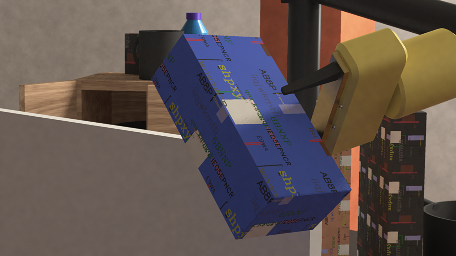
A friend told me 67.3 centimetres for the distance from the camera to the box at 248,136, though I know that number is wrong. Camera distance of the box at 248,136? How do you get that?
Physical size ≈ 20.4 cm
Opposite edges: (185, 33), (303, 230)
Size in pixels = √((303 - 185)² + (230 - 33)²) = 230 px
Focal length ≈ 1040 px
Distance from the camera = focal length · physical size / size in pixels = 1040 · 20.4 / 230 = 92.2 cm
